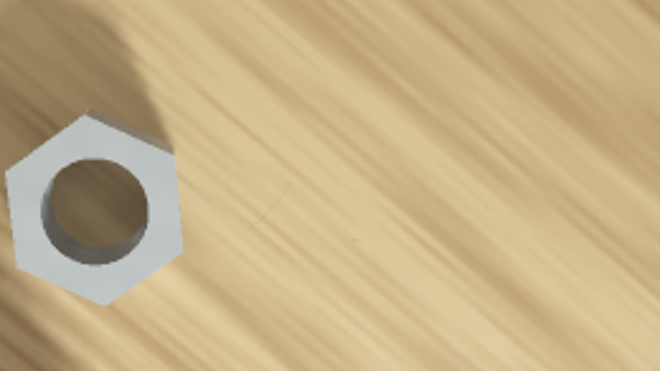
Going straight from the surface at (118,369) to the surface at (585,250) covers 12 cm.
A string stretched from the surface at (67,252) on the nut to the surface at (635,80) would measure 14 cm.
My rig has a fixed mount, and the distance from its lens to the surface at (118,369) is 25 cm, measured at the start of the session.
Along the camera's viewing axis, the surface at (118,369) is 25 cm out.
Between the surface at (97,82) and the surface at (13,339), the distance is 7 cm.
